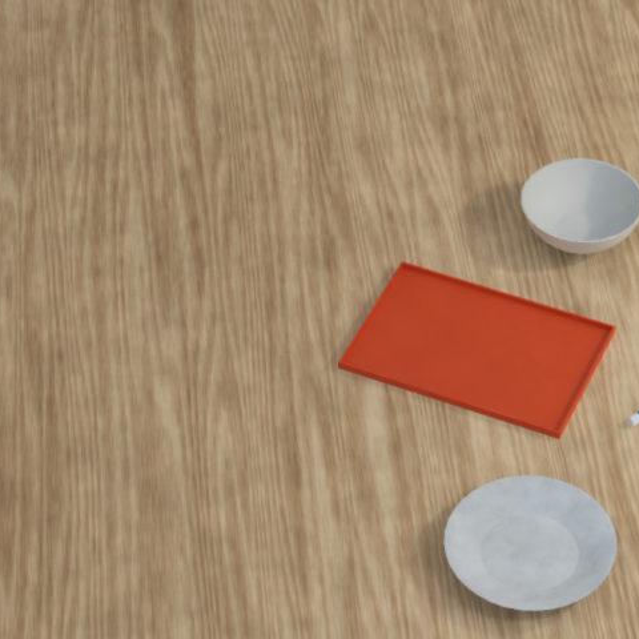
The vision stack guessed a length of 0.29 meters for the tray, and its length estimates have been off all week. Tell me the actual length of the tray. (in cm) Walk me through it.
Distance from the camera ≈ 288.9 cm
Edge pixels: (369, 312), (587, 382)
Apparent size = √((587 − 369)² + (382 − 312)²) = 229 px
Focal length ≈ 2250 px
Real size = distance from the camera × apparent size ÷ focal length = 288.9 × 229 ÷ 2250 = 29.4 cm
